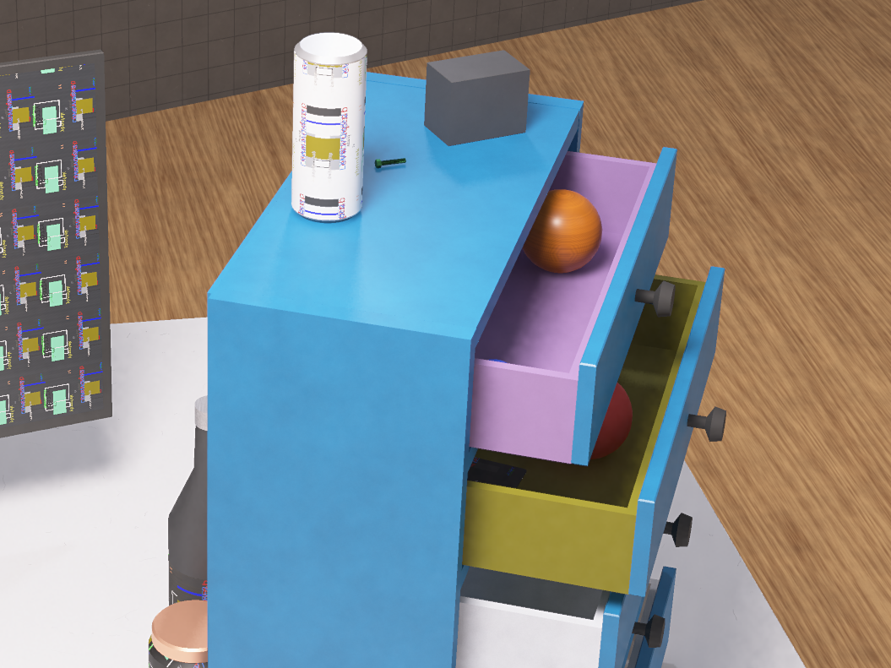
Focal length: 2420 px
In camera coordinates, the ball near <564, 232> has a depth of 1.91 m.
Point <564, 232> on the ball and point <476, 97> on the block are 0.13 m apart.
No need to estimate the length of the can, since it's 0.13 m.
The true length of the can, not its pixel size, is 0.13 m.
